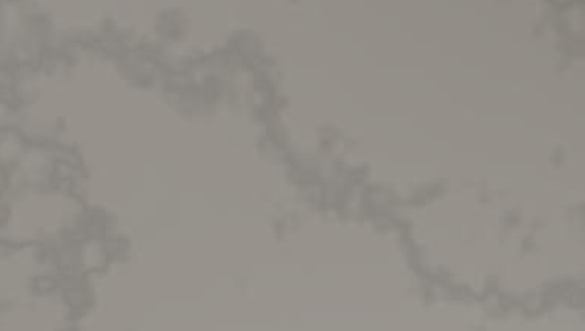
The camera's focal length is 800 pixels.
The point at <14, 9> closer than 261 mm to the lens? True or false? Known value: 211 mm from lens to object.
true
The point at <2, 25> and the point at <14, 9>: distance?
5 mm
